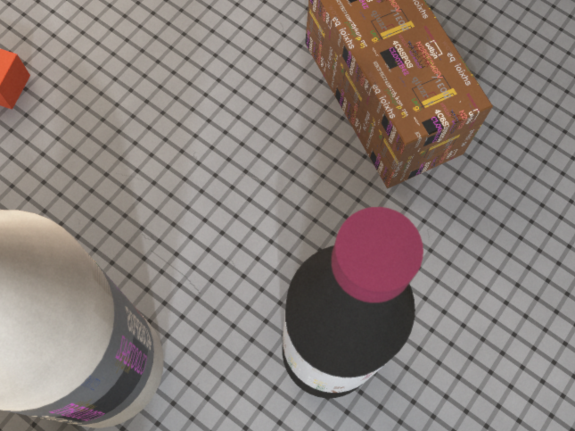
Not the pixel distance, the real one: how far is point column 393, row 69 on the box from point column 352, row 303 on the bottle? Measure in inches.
8.8 in
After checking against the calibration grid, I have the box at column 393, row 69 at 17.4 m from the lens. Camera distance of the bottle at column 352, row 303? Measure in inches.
10.3 in
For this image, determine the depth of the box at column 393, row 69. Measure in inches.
About 17.4 in, going by the photo. Is 17.4 m a typo?
